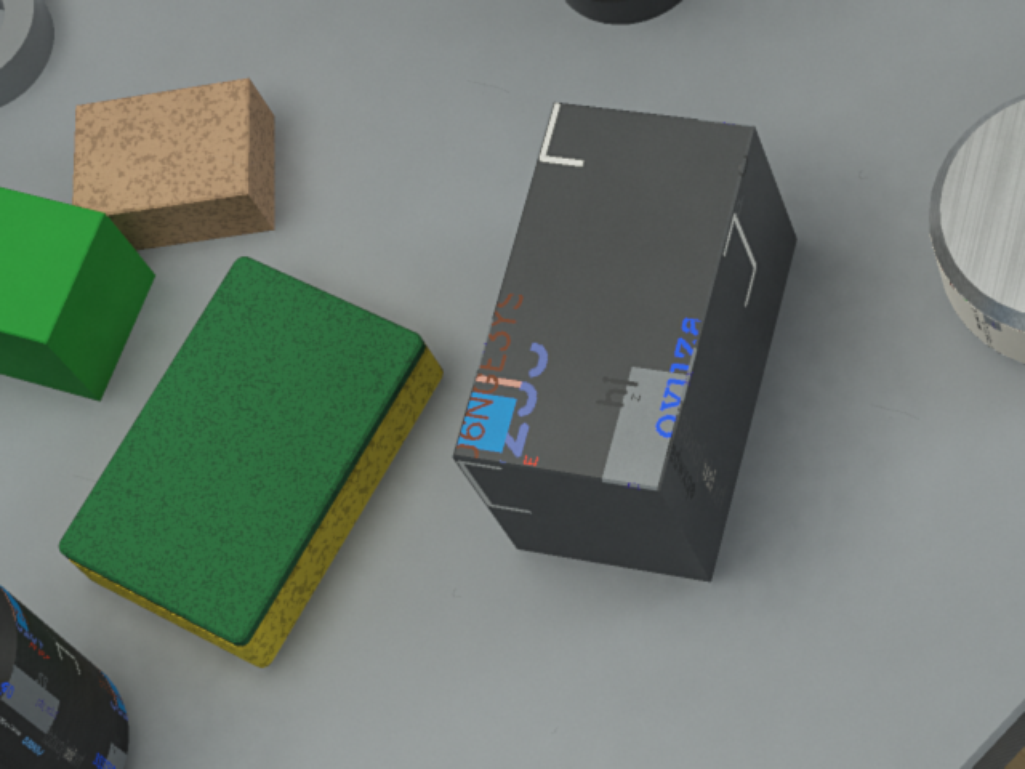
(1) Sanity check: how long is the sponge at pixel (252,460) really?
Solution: ~4.6 inches
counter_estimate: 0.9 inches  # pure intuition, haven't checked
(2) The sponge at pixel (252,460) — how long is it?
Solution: ~4.6 inches
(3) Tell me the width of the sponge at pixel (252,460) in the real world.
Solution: ~3.1 inches
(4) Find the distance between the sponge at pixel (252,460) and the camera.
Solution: ~37.6 inches
